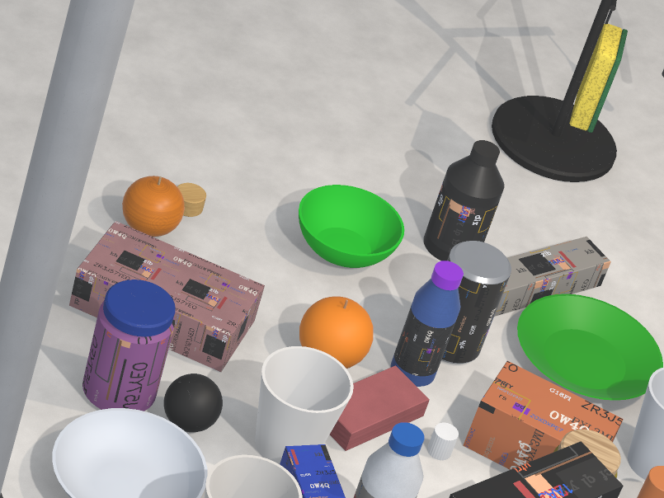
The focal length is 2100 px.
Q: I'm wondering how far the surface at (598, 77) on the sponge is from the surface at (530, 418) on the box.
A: 1.4 feet
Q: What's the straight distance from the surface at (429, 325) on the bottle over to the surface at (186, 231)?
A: 1 foot
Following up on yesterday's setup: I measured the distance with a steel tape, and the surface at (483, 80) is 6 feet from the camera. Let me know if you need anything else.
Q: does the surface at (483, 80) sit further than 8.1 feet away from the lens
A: Nope
